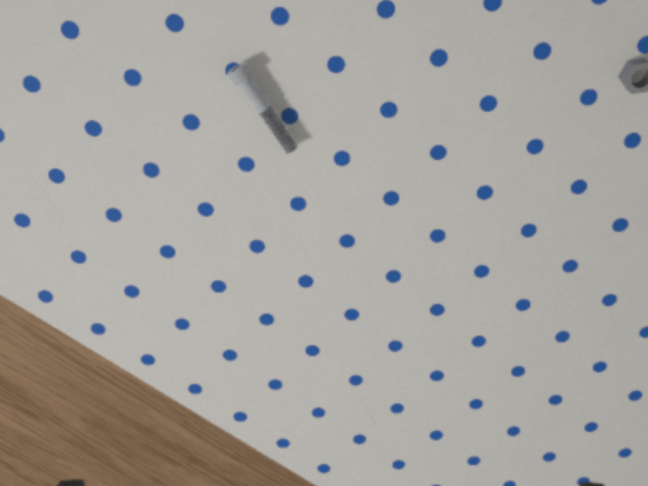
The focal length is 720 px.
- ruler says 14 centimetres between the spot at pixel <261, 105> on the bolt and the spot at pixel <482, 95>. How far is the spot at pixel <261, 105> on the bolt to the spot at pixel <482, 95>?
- 14 centimetres
